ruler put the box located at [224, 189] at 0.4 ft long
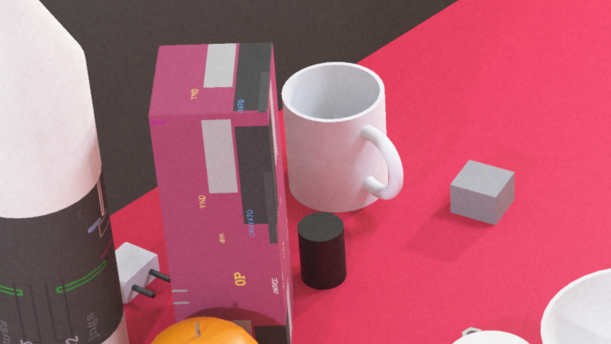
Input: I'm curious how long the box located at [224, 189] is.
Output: 0.4 ft
